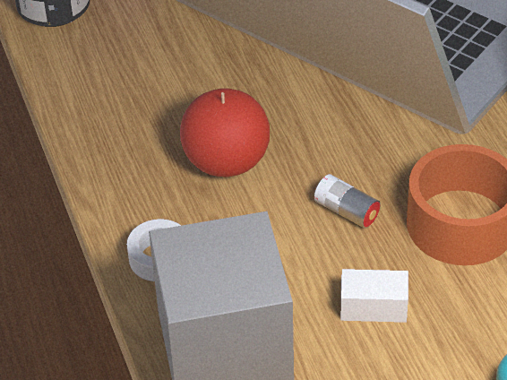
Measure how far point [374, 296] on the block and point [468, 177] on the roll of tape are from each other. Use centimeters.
around 16.1 cm
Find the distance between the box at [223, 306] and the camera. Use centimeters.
around 109.8 cm
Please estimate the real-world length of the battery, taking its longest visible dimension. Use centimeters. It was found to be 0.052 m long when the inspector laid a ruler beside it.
5.2 cm
